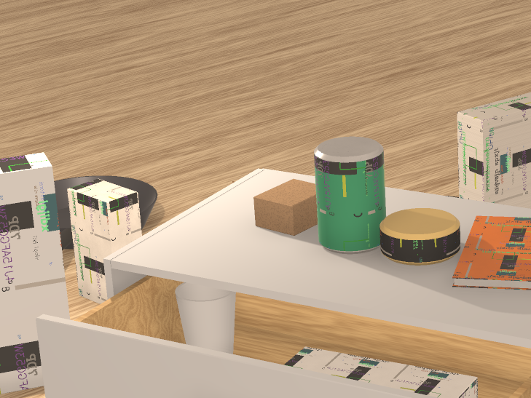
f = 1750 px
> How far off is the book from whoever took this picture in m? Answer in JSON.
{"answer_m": 1.82}
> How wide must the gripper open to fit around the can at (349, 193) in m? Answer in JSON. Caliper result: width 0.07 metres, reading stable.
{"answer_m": 0.07}
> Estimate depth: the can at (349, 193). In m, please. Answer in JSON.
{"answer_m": 1.77}
